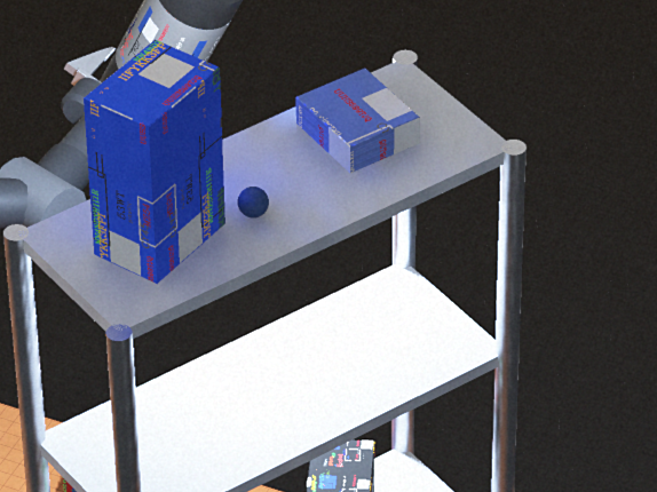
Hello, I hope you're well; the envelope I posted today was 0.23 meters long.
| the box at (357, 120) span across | 0.08 meters |
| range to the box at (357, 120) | 3.12 meters |
